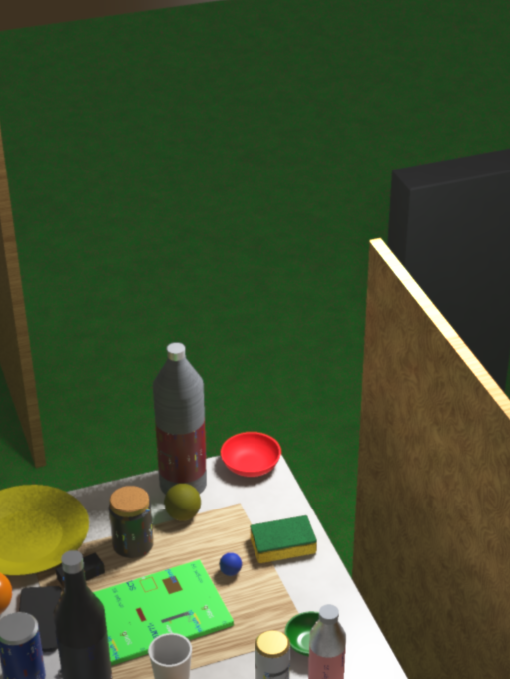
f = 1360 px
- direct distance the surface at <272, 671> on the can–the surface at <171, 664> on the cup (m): 0.18
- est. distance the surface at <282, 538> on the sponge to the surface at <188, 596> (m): 0.2
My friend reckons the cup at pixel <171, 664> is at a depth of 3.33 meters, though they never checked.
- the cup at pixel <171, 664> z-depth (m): 2.1
